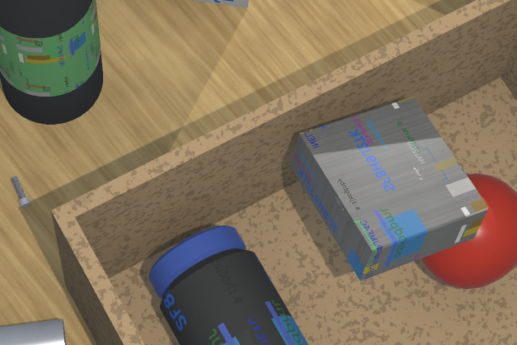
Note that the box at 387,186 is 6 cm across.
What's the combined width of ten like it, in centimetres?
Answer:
60 cm
